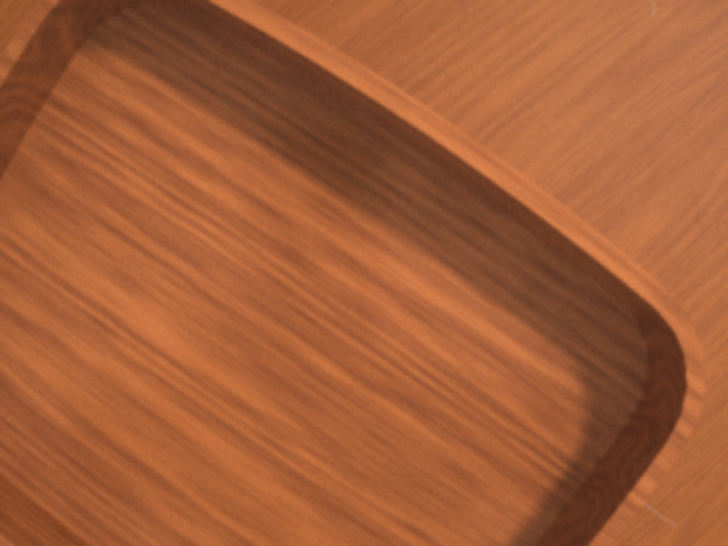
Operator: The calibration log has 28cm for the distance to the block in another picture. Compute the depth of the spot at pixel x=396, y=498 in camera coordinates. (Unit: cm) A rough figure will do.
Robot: 19cm
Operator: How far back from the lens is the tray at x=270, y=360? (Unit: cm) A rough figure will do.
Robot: 19cm
